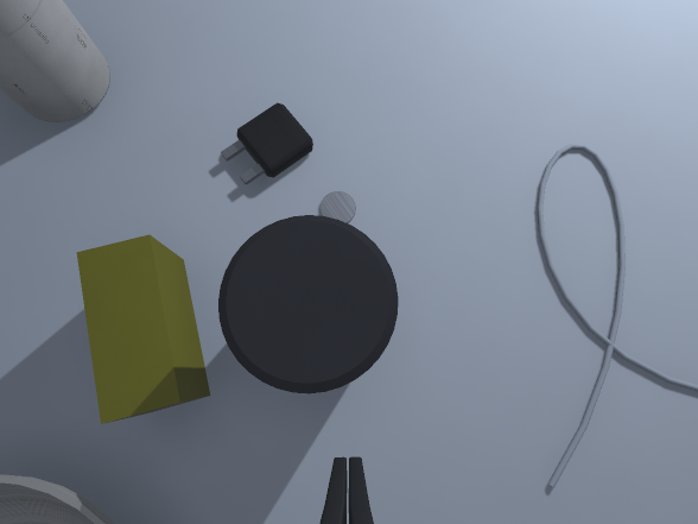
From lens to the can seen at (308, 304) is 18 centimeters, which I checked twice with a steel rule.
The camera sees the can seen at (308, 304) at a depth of 18 centimeters.
